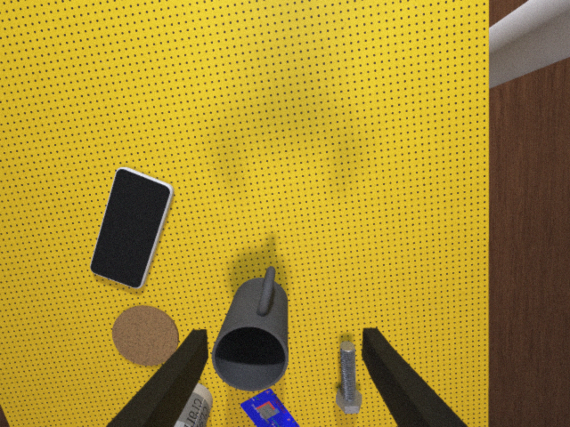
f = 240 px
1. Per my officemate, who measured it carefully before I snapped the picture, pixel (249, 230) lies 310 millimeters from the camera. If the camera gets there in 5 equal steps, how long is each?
It works out to 62 millimeters.
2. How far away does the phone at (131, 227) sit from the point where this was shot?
The range from the camera to the phone at (131, 227) is 302 millimeters.
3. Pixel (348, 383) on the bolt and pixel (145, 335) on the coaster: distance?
A string stretched from pixel (348, 383) on the bolt to pixel (145, 335) on the coaster would measure 280 millimeters.
